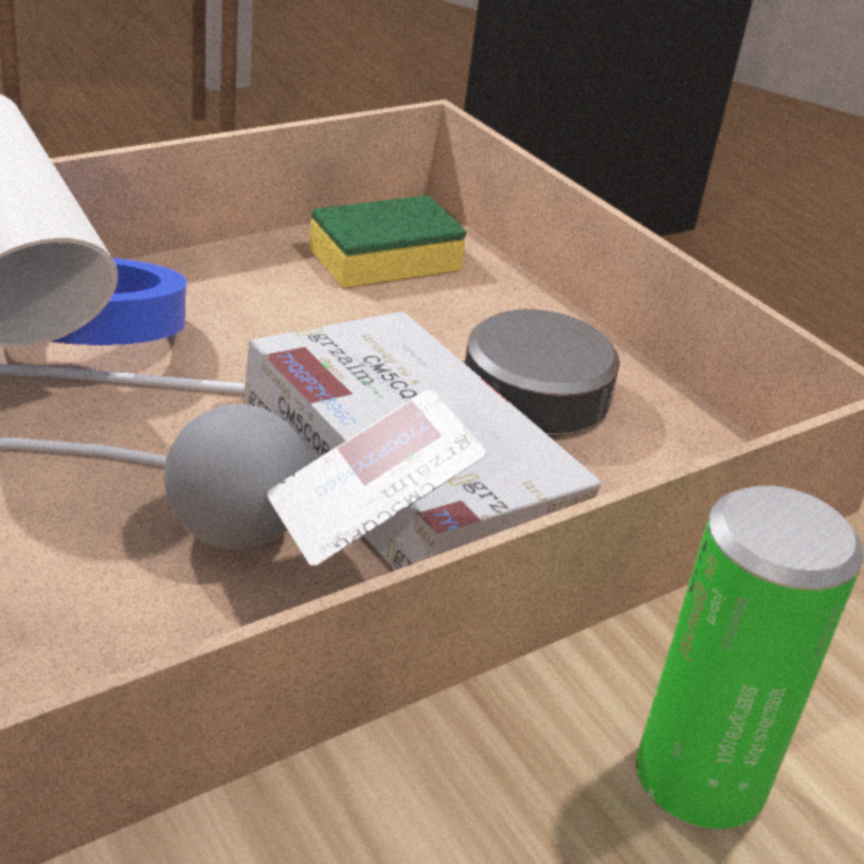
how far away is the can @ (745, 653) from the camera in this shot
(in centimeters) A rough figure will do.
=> I'd estimate 44 centimetres.
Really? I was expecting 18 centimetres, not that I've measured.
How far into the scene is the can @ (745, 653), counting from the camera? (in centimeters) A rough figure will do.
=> It's roughly 44 centimetres from the lens.
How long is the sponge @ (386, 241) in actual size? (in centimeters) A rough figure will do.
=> About 10 centimetres, I think.
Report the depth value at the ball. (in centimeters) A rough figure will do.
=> It's 56 centimetres away.
